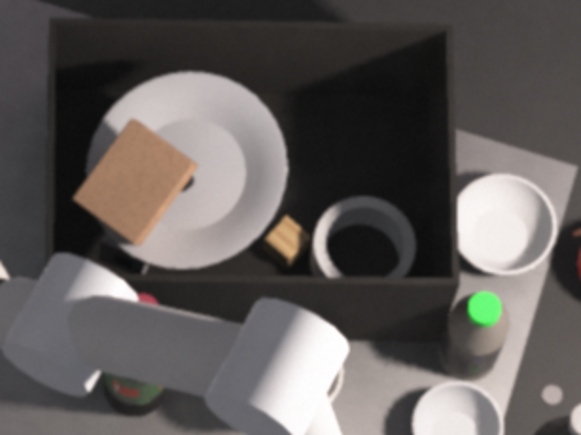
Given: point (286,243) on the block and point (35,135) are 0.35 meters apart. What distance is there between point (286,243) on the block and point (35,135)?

0.35 meters

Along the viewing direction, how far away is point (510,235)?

4.68 meters

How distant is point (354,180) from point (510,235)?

0.21 meters

